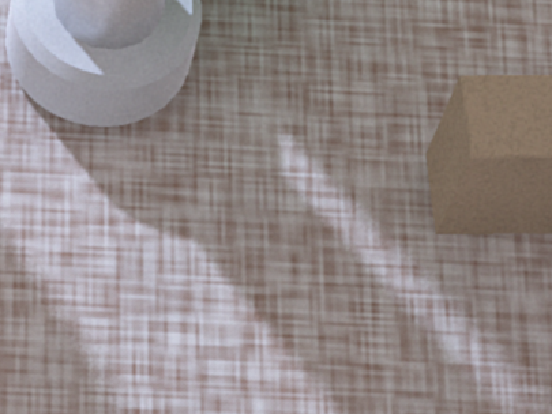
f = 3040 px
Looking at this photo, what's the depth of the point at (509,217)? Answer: 110.1 cm
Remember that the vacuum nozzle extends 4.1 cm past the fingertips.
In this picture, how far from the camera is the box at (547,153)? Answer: 106.1 cm
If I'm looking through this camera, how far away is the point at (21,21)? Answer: 108.4 cm
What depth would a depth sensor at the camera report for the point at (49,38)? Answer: 108 cm
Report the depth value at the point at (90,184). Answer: 109.6 cm
